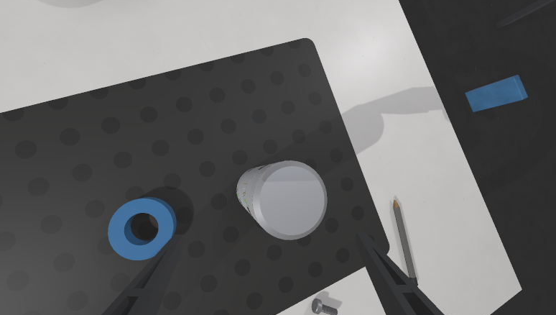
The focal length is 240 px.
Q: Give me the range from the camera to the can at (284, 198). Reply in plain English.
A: It's roughly 15.6 cm from the lens.
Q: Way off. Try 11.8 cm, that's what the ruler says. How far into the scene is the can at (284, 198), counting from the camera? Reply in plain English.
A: From what you told me, 11.8 cm.
